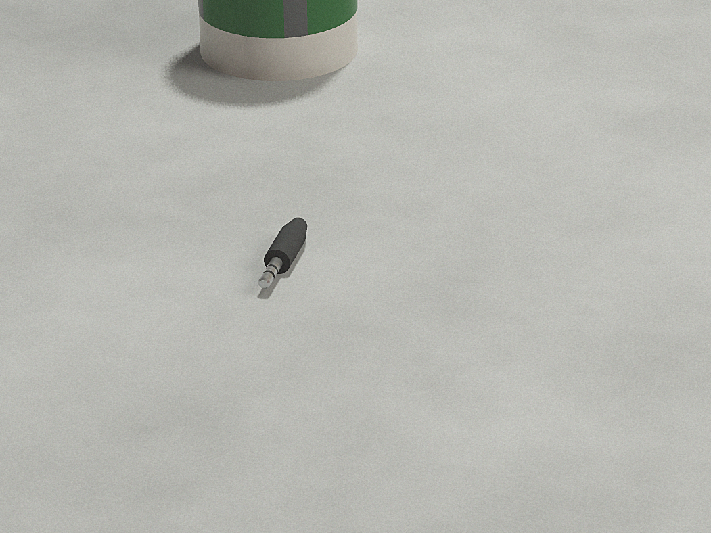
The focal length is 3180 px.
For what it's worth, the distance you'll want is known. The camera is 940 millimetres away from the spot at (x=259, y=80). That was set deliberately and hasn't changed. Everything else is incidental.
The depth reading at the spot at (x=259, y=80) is 940 millimetres.
